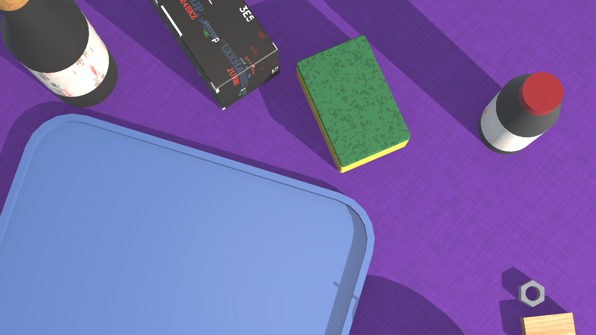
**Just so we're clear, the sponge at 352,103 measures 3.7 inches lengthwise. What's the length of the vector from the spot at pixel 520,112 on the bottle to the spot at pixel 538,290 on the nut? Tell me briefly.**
Straight line: 6.1 inches.

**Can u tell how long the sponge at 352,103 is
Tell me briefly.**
According to the information above, 3.7 inches.

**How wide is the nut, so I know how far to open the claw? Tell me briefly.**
0.8 inches wide.

